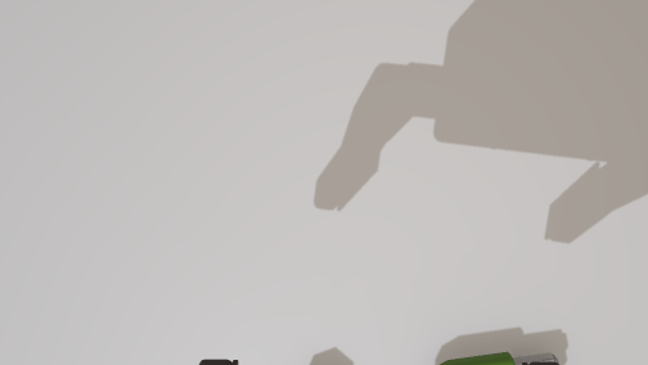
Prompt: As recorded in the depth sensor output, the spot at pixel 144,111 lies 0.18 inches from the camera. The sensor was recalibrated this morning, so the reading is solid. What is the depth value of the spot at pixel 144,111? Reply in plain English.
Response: That 0.18 inches doesn't fit this picture. I'd estimate 7.8 inches.

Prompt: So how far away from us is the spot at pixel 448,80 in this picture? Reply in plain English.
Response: Maybe 6.9 inches.

